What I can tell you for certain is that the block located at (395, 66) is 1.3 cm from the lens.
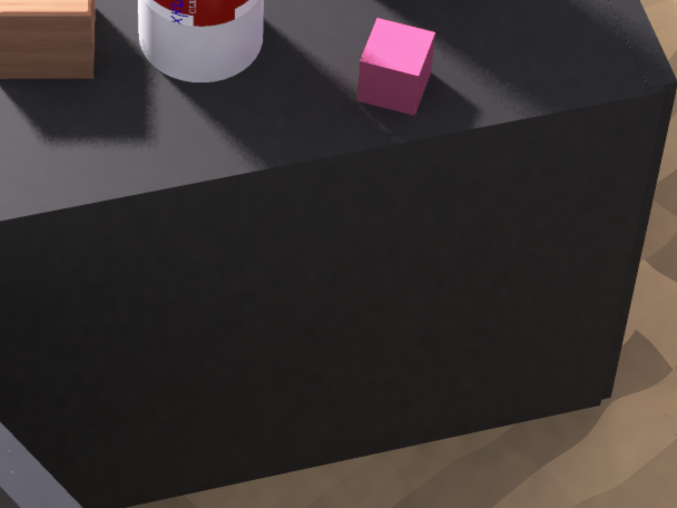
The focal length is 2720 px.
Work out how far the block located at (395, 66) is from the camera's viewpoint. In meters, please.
It looks closer to 1.27 metres, so I'd double-check that 1.3 cm.
